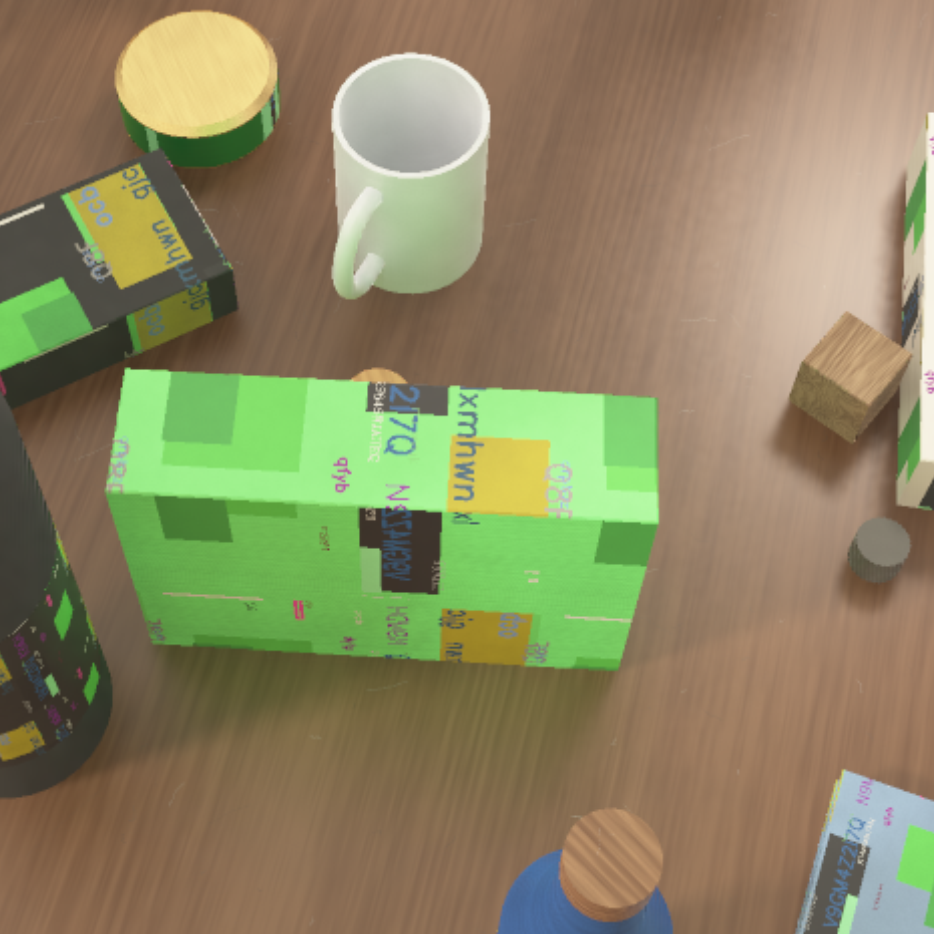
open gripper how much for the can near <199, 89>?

roughly 0.082 m

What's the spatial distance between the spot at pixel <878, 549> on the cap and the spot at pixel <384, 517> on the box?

roughly 0.261 m

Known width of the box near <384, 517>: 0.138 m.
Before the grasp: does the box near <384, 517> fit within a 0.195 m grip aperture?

yes

